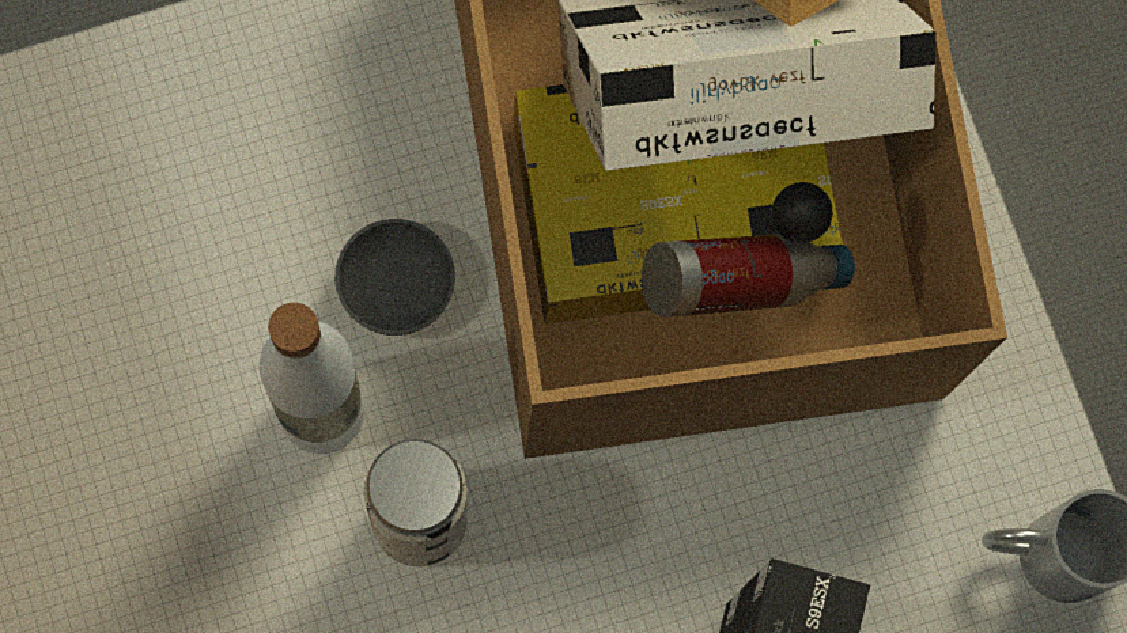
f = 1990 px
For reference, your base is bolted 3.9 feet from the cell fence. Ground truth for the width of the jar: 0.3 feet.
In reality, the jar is 0.3 feet wide.
